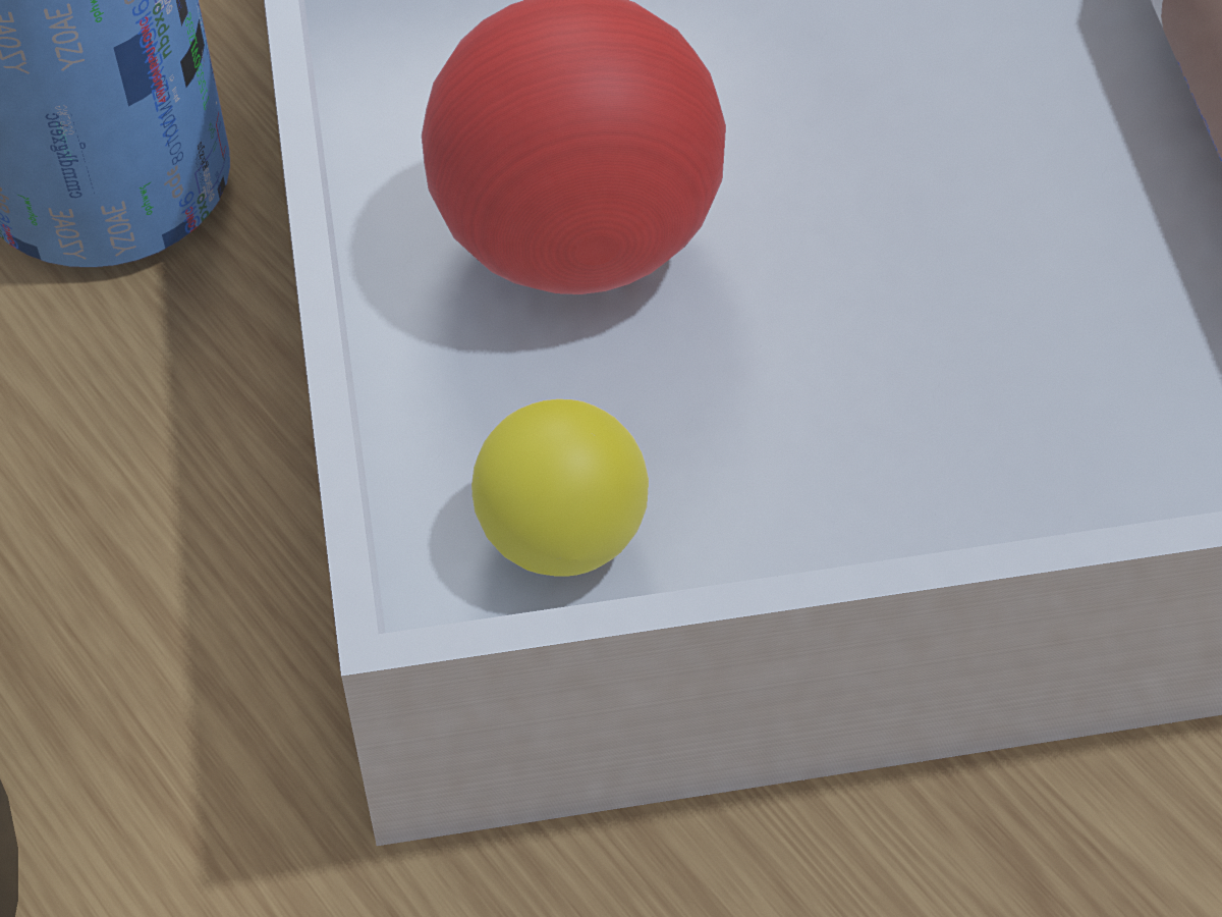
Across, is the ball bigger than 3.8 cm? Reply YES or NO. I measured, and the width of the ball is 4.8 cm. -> YES.
